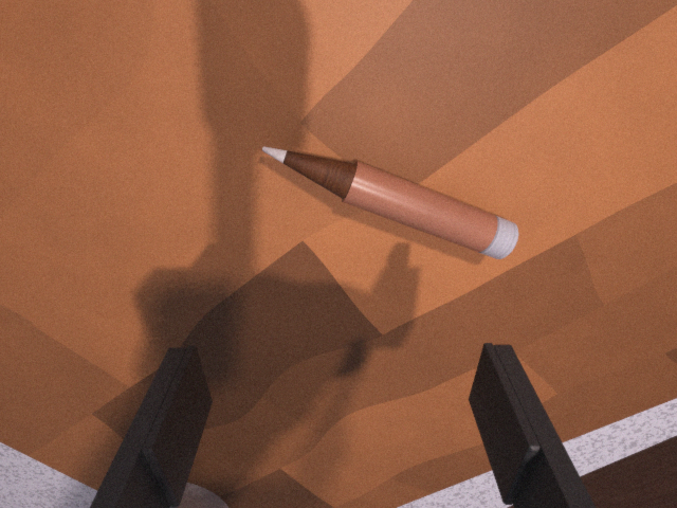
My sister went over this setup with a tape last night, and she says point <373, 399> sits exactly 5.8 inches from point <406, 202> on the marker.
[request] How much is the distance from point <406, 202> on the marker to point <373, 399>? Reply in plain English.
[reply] The answer is 5.8 inches.
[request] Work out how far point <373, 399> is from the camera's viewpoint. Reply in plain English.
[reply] It's 9.8 inches away.
